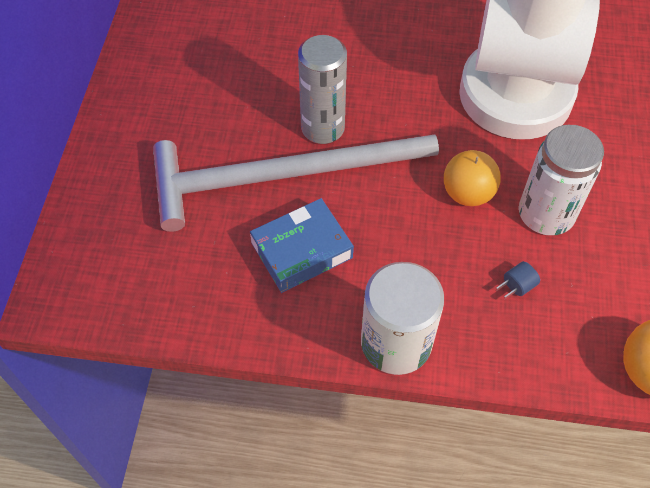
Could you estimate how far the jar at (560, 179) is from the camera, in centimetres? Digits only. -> 83.7
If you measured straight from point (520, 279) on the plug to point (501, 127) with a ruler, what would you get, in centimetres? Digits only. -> 20.8
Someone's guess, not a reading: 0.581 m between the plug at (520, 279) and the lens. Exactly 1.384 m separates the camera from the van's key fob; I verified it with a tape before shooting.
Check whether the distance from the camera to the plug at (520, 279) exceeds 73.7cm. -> Yes.
